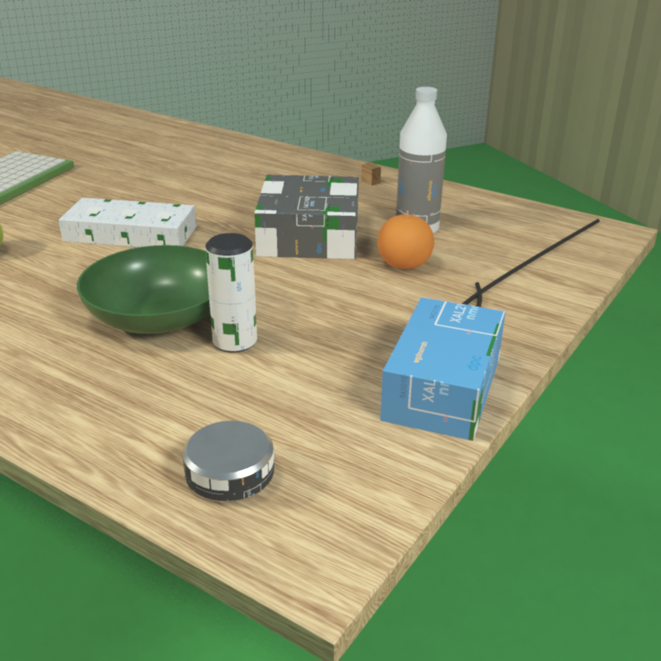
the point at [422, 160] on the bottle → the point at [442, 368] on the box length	46.2cm.
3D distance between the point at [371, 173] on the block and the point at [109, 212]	45.2cm.
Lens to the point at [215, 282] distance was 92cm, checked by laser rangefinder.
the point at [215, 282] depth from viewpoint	92cm.
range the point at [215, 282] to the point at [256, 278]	20.9cm.
